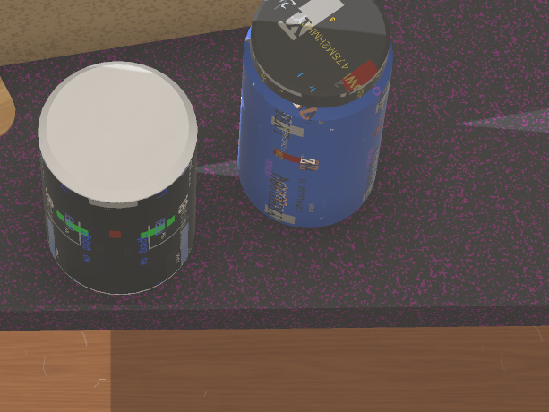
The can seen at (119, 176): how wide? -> Approximately 0.07 metres.
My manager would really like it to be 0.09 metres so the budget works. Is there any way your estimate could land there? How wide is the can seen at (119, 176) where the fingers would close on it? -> 0.07 metres or so.
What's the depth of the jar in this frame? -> Estimated at 1.21 metres.
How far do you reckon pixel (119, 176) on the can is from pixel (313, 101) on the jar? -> My estimate is 0.1 metres.
